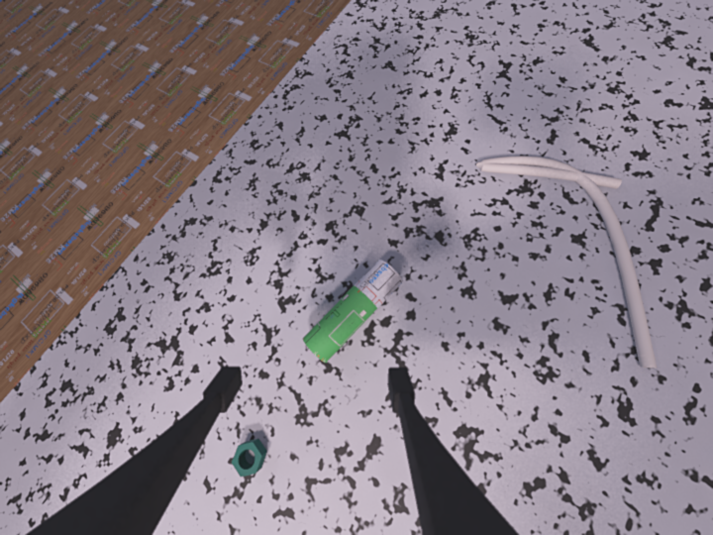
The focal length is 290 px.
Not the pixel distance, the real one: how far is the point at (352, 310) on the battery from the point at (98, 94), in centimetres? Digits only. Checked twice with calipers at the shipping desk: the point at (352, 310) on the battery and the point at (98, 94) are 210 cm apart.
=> 210
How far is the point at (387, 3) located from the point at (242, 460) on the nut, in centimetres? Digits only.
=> 39.5
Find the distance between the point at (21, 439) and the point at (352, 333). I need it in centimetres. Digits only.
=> 23.4
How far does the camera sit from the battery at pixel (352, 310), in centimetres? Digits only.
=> 16.9
